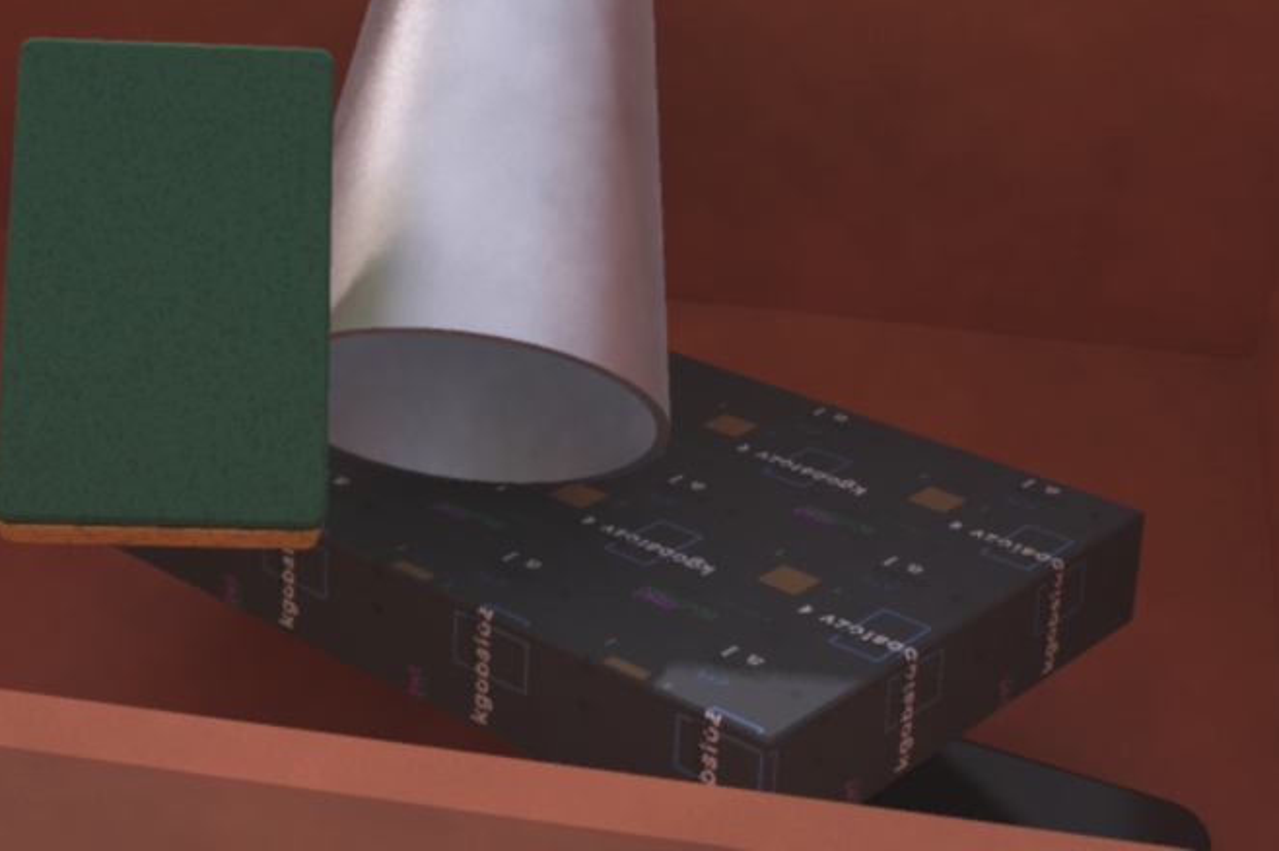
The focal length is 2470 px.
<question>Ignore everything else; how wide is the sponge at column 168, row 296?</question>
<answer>I'd say 0.062 m.</answer>
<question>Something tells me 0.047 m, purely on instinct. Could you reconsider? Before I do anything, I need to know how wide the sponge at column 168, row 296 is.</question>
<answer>I'd estimate 0.062 m.</answer>
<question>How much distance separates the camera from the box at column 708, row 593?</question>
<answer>Maybe 0.515 m.</answer>
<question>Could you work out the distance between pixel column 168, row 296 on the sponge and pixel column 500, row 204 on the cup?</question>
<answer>Looks like 0.074 m.</answer>
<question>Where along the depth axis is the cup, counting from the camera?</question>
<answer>0.504 m from the camera.</answer>
